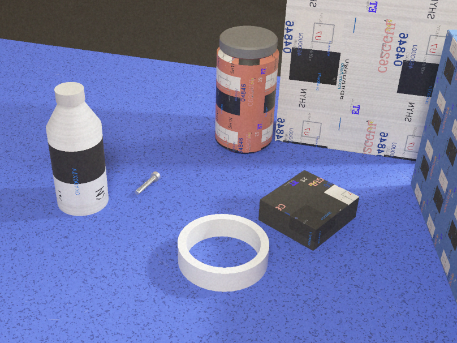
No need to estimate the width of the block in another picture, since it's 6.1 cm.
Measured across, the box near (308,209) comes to 8.3 cm.
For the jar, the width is 7.2 cm.
